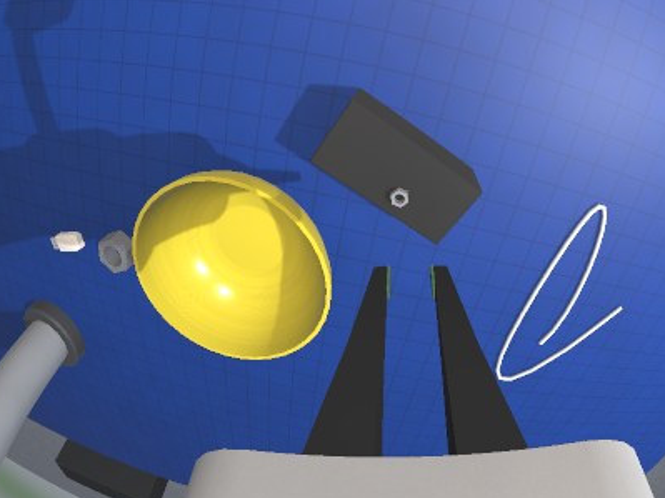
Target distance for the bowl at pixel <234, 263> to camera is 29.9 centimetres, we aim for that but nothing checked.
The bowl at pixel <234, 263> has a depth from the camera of 34.4 centimetres.
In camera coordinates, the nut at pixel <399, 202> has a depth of 24.5 centimetres.
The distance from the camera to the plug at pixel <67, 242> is 36 centimetres.
